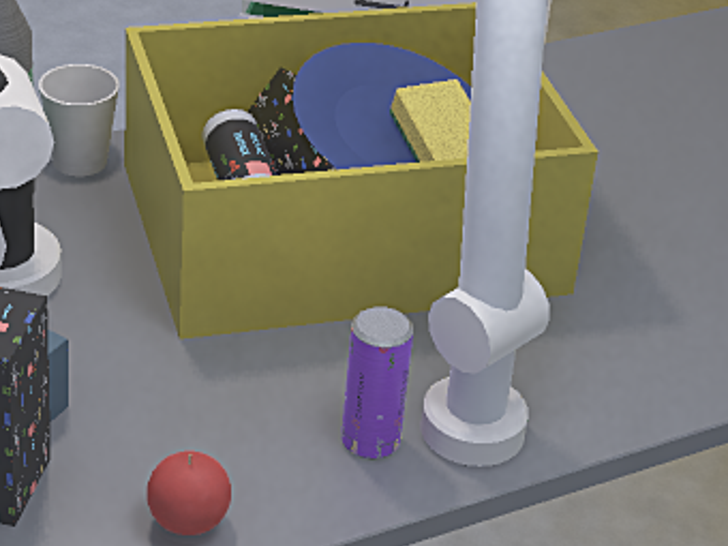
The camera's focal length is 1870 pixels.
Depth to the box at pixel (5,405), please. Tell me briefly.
Looks like 4.8 feet.
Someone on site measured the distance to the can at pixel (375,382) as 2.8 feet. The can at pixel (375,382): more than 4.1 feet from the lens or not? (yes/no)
No
